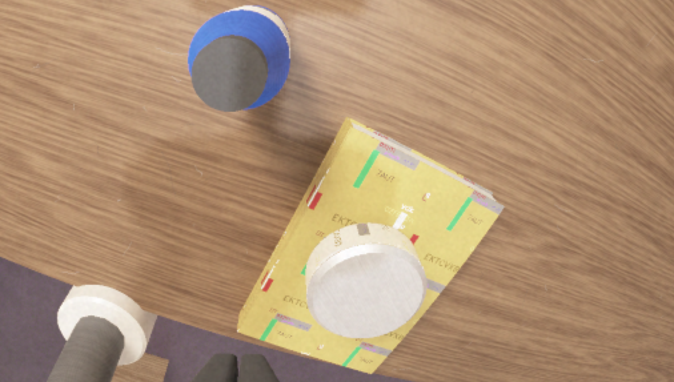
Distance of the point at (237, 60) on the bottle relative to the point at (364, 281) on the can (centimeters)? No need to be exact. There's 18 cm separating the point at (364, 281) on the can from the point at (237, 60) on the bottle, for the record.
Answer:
18 cm
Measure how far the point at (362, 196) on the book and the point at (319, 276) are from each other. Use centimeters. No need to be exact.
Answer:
6 cm
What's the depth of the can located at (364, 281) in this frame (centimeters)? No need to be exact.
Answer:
29 cm
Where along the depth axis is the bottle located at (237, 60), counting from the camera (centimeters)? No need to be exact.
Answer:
16 cm
